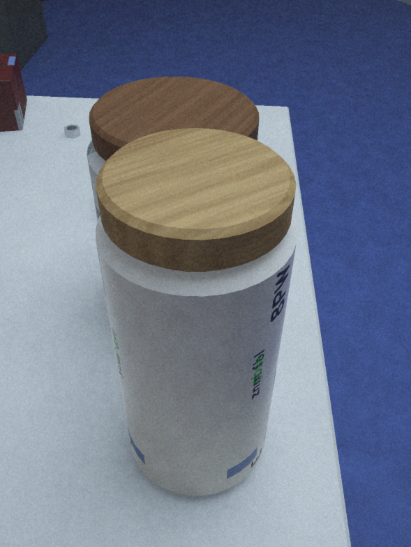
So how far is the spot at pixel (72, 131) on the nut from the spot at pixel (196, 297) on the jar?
Estimated: 36.7 cm.
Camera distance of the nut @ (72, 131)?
It's roughly 46.7 cm from the lens.
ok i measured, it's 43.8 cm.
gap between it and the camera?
No need to estimate: it's 43.8 cm.
